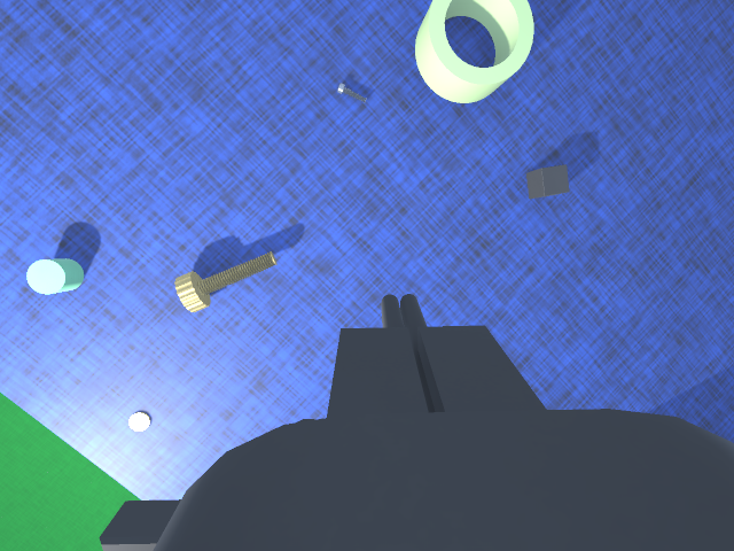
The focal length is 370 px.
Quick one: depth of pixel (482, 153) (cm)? 41.8
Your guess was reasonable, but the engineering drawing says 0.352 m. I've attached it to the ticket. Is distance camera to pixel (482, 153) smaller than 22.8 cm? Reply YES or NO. NO.
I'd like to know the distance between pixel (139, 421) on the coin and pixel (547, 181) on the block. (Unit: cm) 42.4
